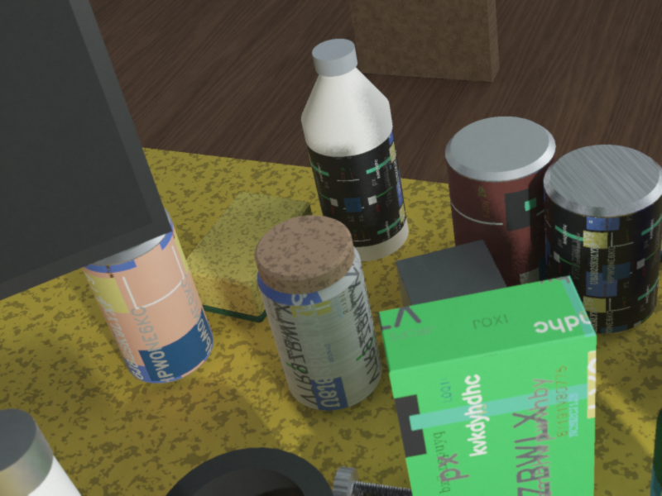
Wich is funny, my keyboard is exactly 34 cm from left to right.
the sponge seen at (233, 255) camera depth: 69.6 cm
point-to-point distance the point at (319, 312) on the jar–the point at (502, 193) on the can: 15.2 cm
